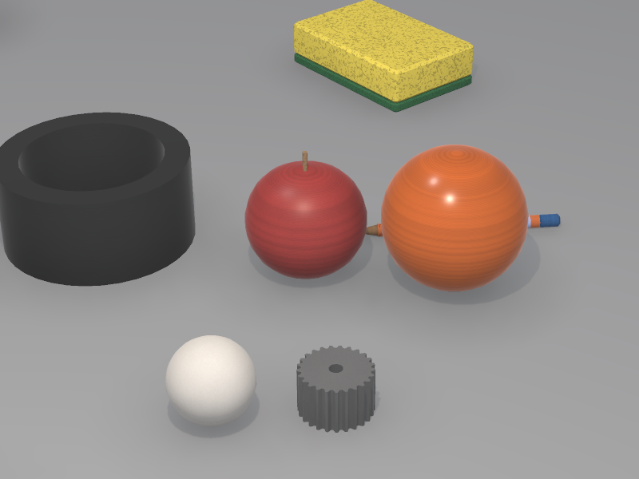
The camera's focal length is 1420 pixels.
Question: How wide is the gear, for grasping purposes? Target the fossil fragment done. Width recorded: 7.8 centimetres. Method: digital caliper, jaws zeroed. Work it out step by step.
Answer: Depth ≈ 62.2 cm
Opposite edges: (297, 389), (375, 389)
Size in the image = 375 − 297 = 78 px
Real size = depth × size in the image / focal length = 62.2 × 78 / 1420 = 3.4 cm
